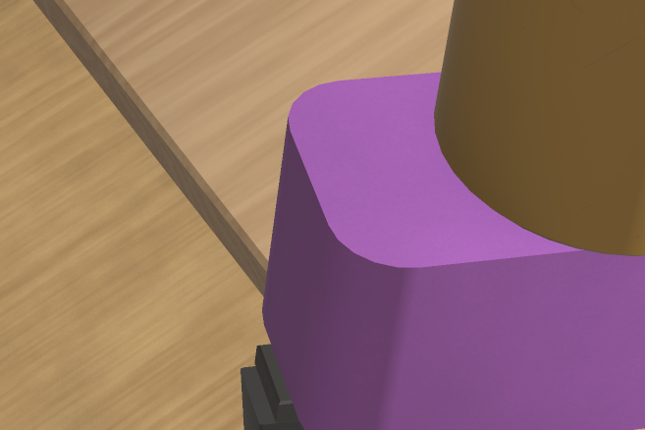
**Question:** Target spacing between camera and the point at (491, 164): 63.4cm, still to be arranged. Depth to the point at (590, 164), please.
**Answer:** about 48cm

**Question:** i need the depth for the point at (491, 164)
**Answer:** about 49.3cm

